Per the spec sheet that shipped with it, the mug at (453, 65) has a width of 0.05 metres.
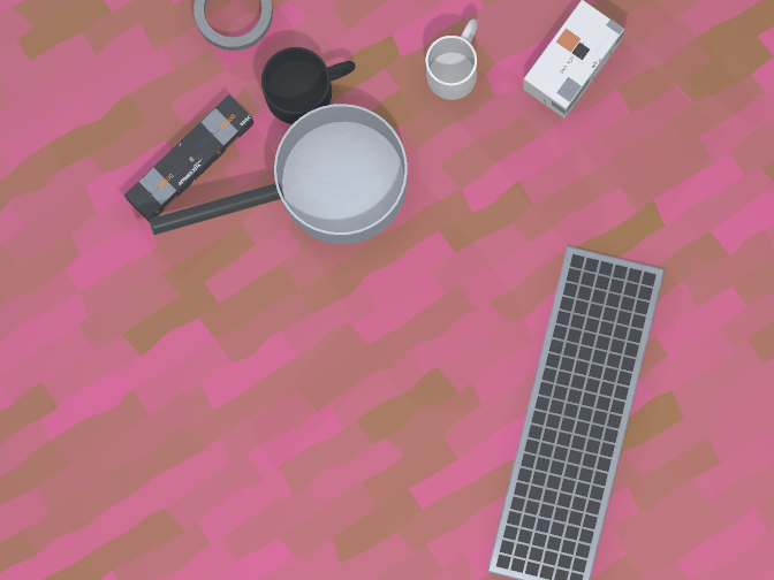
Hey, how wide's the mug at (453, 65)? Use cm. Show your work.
Actual size = 5.0 cm (from the question)
No estimate is needed, so the answer is 5.0 cm.
